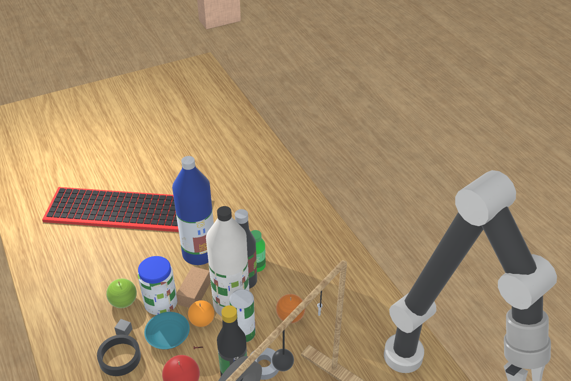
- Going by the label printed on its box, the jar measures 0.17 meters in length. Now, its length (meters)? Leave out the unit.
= 0.17
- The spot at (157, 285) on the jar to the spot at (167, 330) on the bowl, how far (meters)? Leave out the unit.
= 0.15
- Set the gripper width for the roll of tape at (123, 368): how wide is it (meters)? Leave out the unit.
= 0.11
